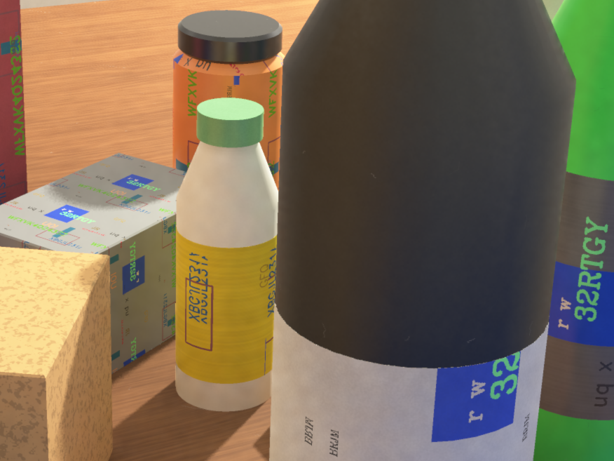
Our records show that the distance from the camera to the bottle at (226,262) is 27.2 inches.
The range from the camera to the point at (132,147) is 40.8 inches.
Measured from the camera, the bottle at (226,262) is 27.2 inches away.
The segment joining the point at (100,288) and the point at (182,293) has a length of 3.1 inches.
